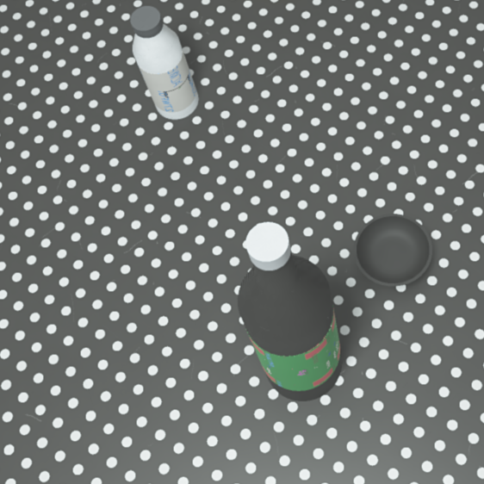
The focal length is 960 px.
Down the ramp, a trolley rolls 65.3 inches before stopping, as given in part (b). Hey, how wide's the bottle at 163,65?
1.9 inches.
